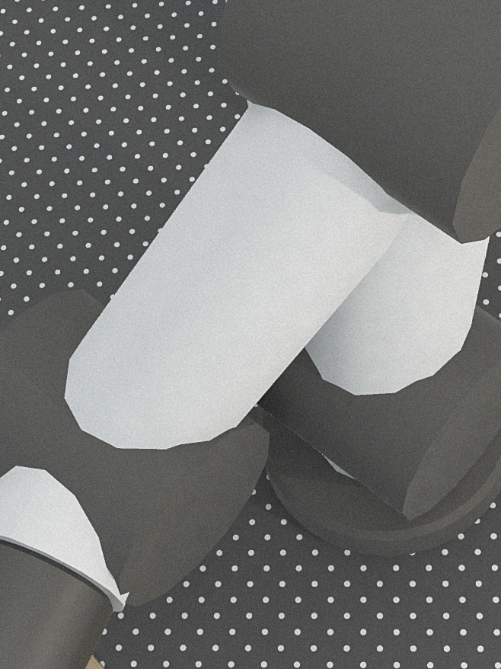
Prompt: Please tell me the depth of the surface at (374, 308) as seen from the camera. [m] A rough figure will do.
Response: about 0.74 m

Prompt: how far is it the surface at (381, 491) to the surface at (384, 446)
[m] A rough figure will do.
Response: about 0.03 m

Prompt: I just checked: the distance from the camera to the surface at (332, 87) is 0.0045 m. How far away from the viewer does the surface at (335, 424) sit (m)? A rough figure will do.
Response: about 0.81 m

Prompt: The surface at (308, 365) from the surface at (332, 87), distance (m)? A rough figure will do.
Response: about 0.22 m

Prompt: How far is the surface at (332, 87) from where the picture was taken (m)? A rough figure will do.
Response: That 0.0045 m doesn't fit this picture. I'd estimate 0.62 m.

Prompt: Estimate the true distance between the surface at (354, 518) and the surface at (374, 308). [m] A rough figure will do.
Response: about 0.19 m

